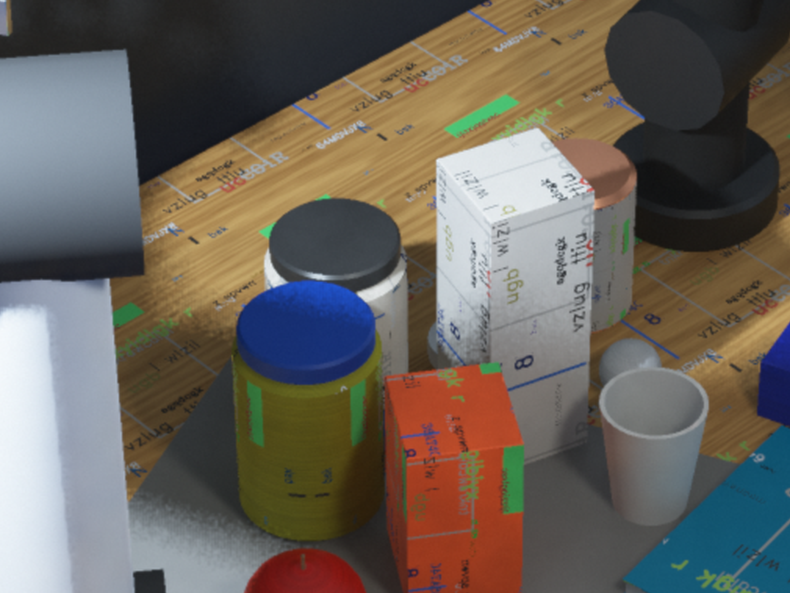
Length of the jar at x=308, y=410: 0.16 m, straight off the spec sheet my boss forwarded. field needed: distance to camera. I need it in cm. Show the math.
True size ≈ 16.0 cm (your figure)
Opposite edges: (305, 282), (310, 540)
Apparent size = √((310 - 305)² + (540 - 282)²) = 258 px
Focal length ≈ 3510 px
Depth = focal length · true size / apparent size = 3510 · 16.0 / 258 = 217.7 cm
